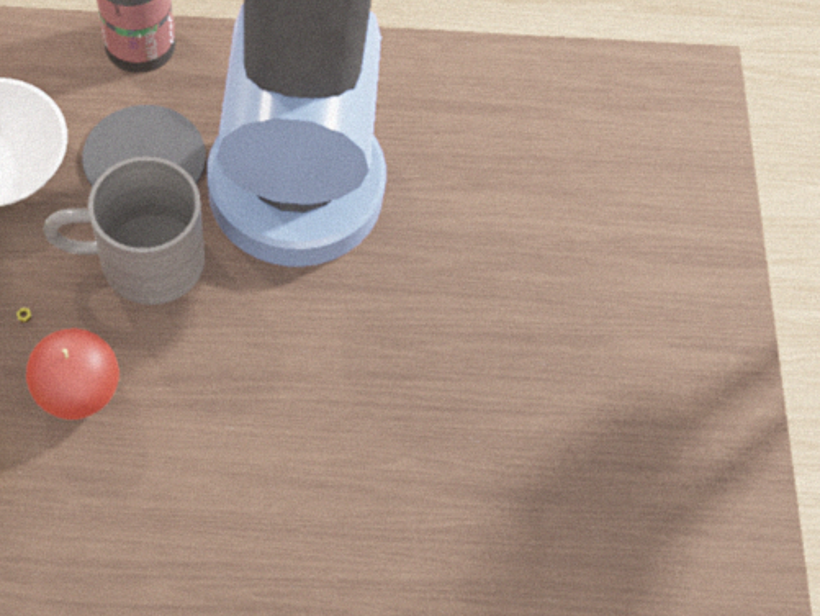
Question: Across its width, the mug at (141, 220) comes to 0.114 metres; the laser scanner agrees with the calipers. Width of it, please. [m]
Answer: 0.114 meters

